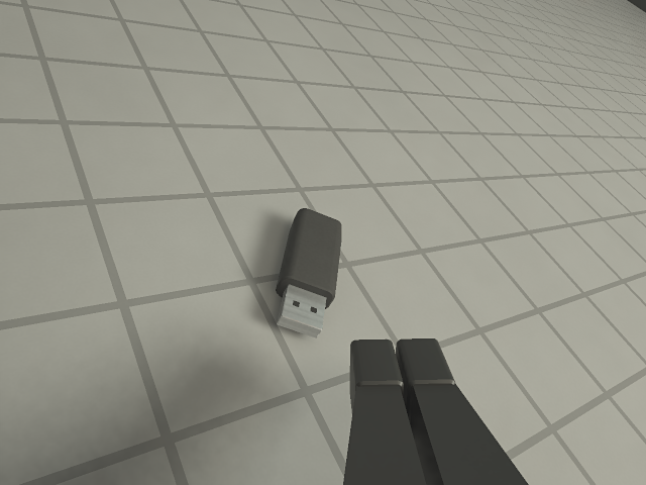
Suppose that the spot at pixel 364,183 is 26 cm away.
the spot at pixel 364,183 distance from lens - 26 cm
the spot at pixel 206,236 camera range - 19.2 cm
